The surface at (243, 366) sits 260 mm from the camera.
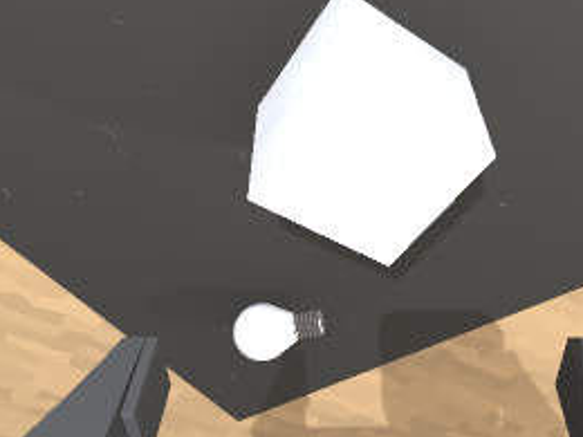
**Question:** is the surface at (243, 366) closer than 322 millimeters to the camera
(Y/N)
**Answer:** Y

